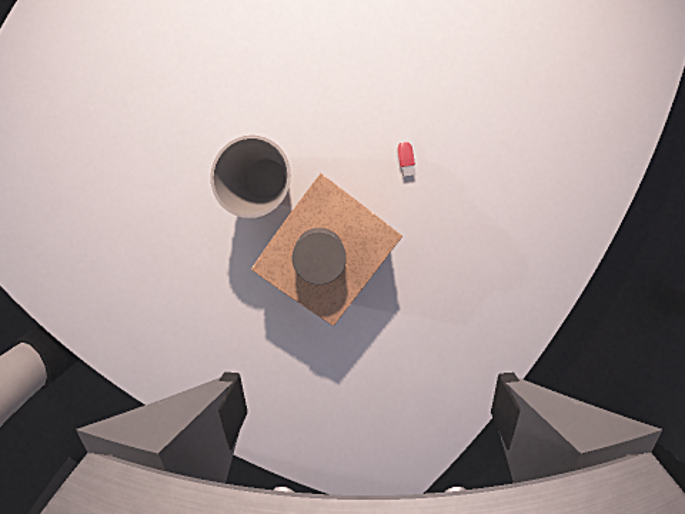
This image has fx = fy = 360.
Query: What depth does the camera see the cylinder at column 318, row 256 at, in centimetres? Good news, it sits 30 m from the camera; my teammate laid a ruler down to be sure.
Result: It looks closer to 30.1 cm, so I'd double-check that 30 m.
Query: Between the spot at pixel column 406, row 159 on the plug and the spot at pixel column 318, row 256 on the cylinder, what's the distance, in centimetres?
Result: 17 cm
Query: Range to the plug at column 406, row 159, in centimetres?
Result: 39.3 cm
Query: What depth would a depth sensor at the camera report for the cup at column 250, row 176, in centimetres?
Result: 39.2 cm
